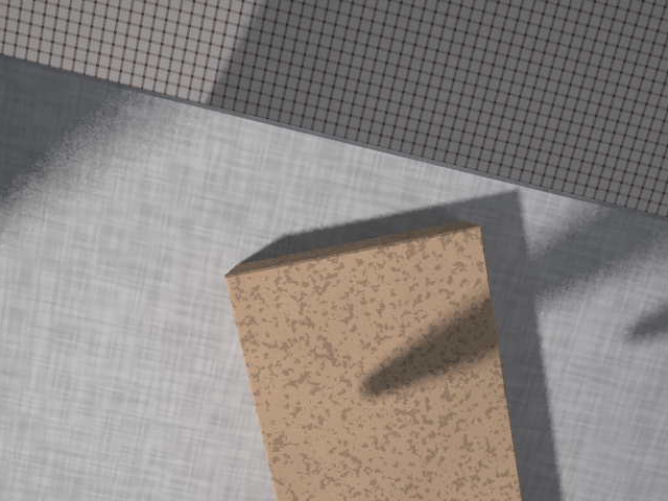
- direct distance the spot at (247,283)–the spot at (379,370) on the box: 5.8 cm
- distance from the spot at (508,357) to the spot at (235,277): 11.8 cm
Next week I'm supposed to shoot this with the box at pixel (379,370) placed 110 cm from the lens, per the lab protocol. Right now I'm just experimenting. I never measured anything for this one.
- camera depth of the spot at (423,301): 17.6 cm
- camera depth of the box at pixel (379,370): 17.9 cm
